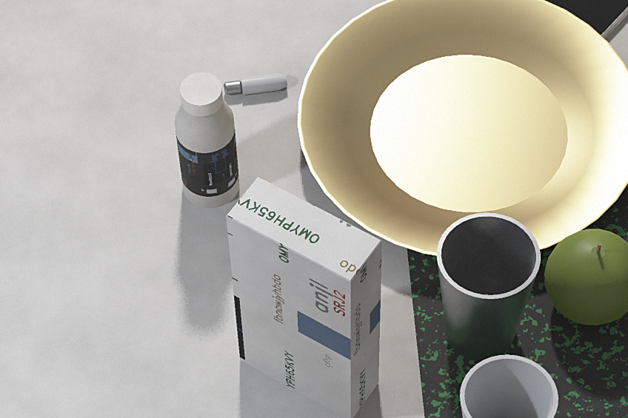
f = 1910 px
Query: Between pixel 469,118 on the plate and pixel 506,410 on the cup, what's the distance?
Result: Roughly 0.27 m
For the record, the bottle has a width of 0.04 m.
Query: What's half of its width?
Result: 0.02 m
